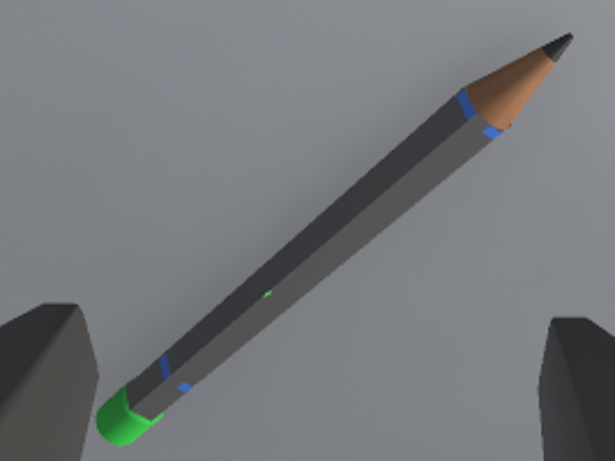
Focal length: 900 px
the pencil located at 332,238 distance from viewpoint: 14.5 centimeters
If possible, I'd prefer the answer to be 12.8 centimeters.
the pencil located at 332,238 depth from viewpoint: 14.5 centimeters
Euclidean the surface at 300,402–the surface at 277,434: 1.3 centimeters
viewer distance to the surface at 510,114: 12.6 centimeters
